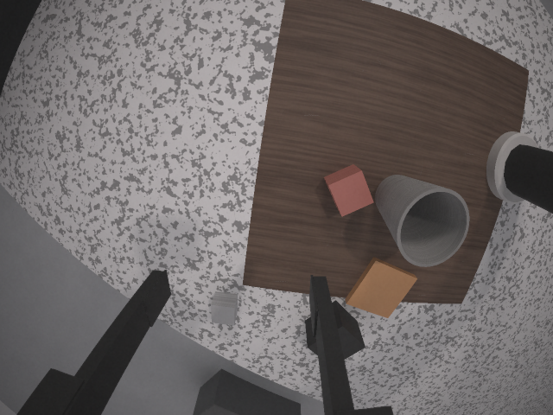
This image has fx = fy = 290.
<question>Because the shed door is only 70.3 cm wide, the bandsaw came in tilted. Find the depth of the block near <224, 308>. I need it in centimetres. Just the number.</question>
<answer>31.9</answer>
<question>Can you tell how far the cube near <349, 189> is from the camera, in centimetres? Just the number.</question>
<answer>26.4</answer>
